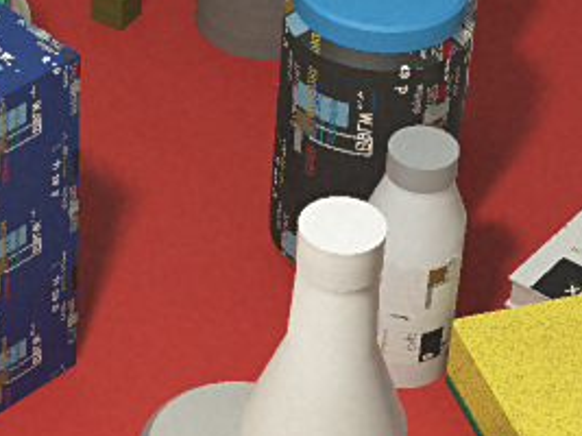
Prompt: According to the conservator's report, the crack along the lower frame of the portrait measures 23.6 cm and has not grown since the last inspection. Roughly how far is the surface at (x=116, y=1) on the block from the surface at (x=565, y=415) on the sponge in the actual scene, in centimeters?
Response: About 37.3 cm

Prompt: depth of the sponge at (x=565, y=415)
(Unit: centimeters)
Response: About 111.6 cm

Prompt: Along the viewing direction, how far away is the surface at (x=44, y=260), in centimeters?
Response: About 111.7 cm

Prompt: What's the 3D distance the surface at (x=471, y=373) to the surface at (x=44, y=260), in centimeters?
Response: About 19.1 cm

